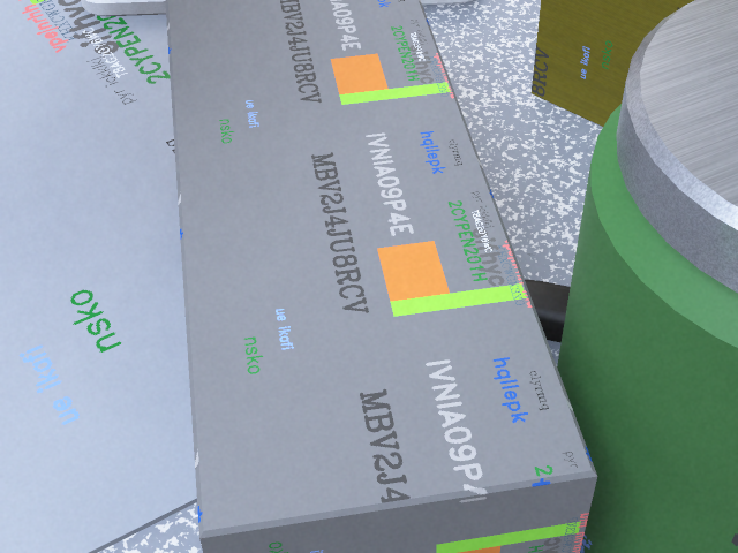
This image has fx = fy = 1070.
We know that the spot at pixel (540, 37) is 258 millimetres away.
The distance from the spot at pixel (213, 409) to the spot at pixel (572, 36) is 150 millimetres.
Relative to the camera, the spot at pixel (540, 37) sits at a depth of 258 millimetres.
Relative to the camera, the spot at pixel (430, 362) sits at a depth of 144 millimetres.
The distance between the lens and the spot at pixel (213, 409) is 139 millimetres.
